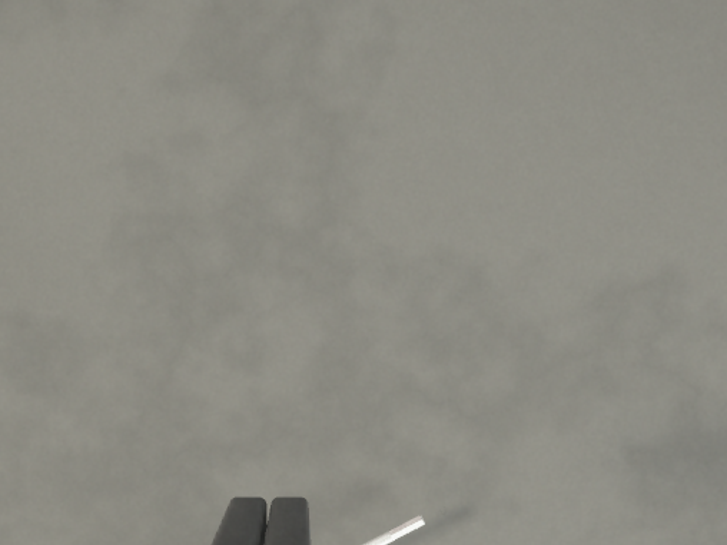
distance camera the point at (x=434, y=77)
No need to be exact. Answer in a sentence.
The depth of the point at (x=434, y=77) is 0.22 meters.
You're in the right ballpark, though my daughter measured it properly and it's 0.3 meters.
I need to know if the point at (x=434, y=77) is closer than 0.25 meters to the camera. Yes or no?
No
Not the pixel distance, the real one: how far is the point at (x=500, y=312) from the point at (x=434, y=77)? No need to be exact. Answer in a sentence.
A string stretched from the point at (x=500, y=312) to the point at (x=434, y=77) would measure 0.1 meters.
